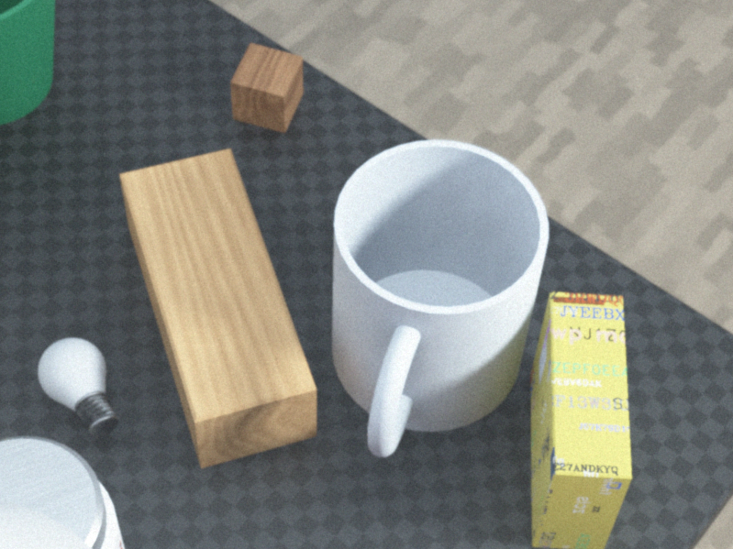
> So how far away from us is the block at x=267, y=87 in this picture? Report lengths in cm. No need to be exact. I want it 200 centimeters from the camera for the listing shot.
70
